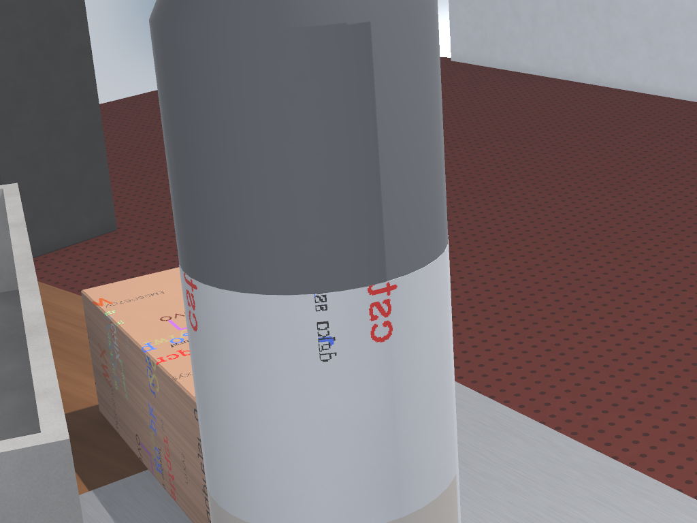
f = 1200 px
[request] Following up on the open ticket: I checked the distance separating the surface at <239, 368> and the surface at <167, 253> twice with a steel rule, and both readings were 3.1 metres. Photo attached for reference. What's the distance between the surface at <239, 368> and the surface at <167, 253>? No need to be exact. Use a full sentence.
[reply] The Euclidean distance from the surface at <239, 368> to the surface at <167, 253> measures 3.1 metres.
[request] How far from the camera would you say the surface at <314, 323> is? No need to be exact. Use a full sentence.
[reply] The depth of the surface at <314, 323> is 0.36 metres.
